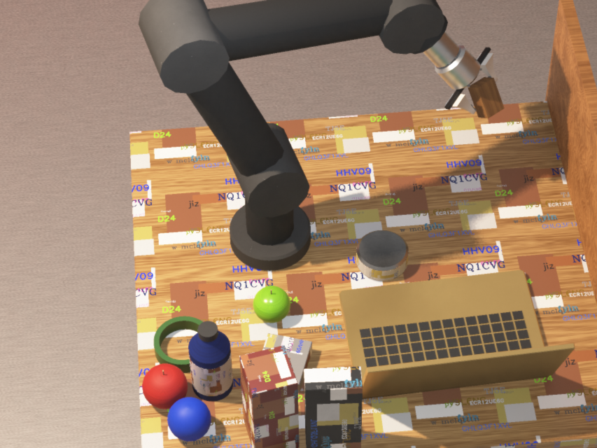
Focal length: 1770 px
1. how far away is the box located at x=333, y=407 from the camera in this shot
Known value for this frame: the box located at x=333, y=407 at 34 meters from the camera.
That 34 meters doesn't fit this picture. I'd estimate 2.59 meters.
